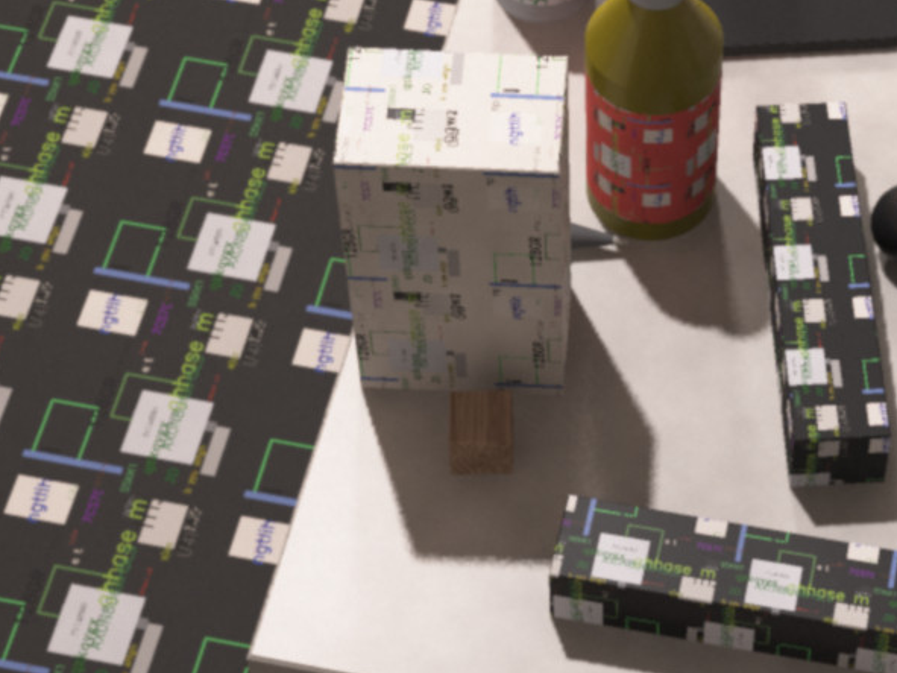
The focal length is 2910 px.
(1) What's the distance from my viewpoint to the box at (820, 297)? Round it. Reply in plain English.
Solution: The camera is 141 cm from the box at (820, 297).
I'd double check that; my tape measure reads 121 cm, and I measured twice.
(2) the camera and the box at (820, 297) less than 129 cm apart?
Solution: yes
